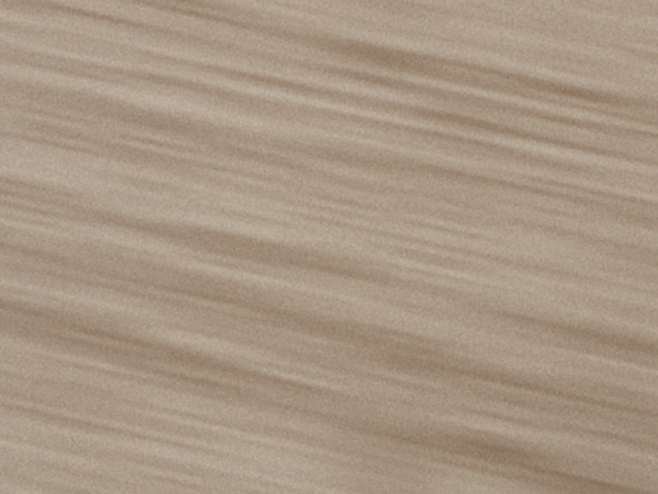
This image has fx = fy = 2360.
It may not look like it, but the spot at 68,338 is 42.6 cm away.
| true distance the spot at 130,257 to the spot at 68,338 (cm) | 1.8 |
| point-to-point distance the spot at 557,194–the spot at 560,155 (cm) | 0.8 |
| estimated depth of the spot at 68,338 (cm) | 42.6 |
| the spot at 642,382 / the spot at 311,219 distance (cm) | 6.7 |
